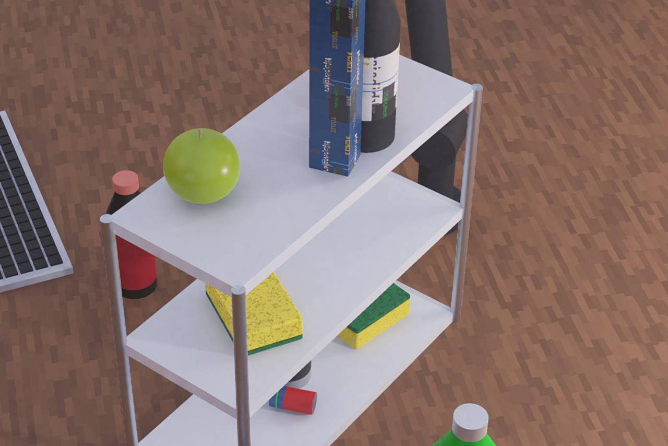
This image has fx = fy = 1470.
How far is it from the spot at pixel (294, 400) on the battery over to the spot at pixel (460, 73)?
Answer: ~0.73 m
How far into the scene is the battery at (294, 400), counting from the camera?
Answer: ~1.64 m
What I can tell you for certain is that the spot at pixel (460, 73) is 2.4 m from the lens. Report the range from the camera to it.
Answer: 2.4 m
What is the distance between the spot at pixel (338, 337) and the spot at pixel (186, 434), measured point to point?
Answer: ~0.25 m
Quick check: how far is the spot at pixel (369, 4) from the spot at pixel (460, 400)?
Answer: ~0.58 m
